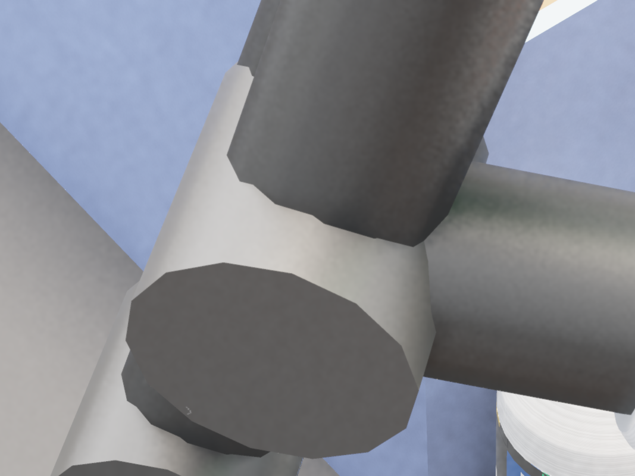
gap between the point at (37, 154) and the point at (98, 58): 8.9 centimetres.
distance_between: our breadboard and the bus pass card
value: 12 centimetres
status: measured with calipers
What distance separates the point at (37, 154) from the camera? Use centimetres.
65.2 centimetres

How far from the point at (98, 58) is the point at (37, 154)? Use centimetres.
8.9 centimetres

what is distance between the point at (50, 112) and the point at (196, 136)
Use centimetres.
9.4 centimetres

